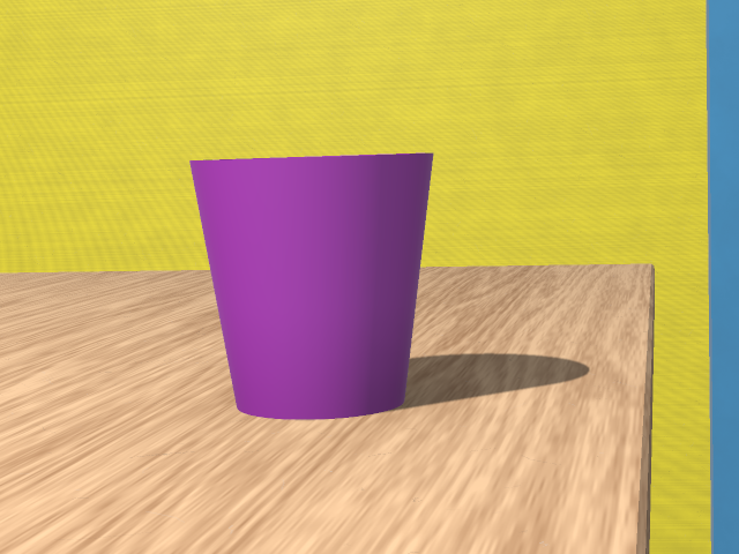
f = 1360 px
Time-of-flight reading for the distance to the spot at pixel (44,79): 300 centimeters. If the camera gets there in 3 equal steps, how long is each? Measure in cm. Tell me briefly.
Going by the figure you gave, it's 100 cm.
